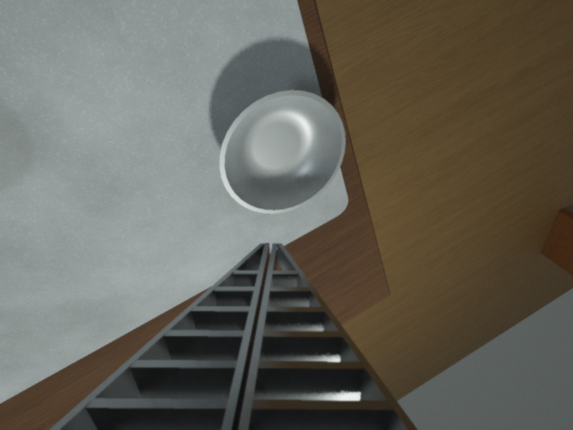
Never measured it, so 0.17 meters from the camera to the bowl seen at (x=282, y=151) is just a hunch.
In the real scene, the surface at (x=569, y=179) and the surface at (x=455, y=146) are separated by 1.27 meters, point to point.
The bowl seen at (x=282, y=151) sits 0.229 meters from the camera.
